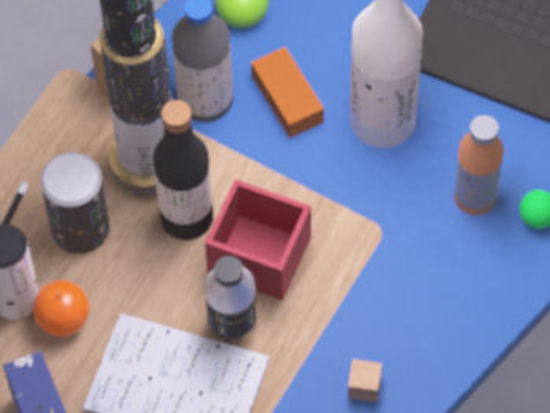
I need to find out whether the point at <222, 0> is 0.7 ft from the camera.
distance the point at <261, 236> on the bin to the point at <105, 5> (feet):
1.3
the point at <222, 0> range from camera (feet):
8.7
